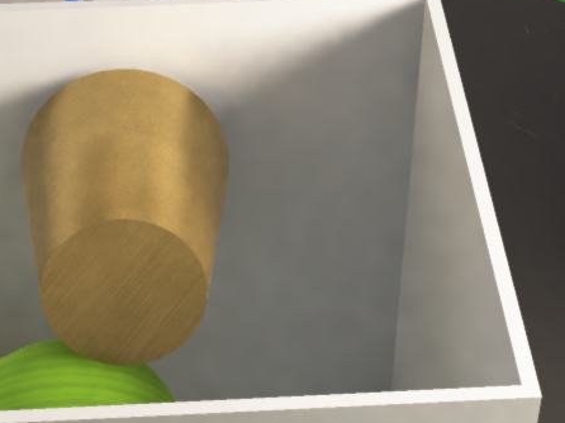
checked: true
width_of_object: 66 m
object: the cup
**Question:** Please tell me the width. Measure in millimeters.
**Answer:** I think there's been a mix-up: it looks like 66 mm, not 66 m.

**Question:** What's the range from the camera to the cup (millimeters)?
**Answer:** approx. 599 mm

